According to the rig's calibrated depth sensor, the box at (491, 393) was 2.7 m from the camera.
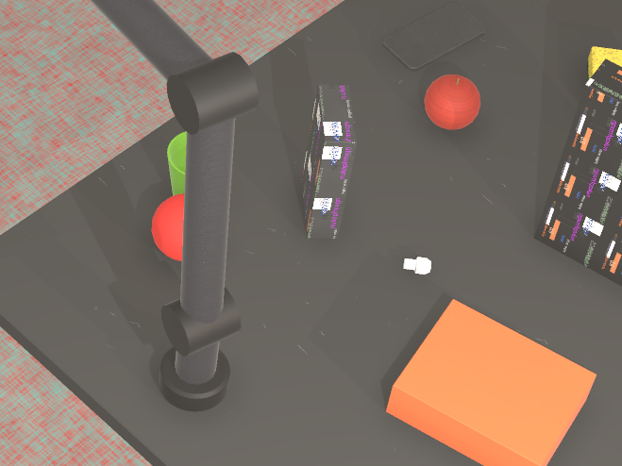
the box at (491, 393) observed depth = 2.7 m
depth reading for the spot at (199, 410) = 2.7 m
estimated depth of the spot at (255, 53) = 4.8 m
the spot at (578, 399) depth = 2.7 m
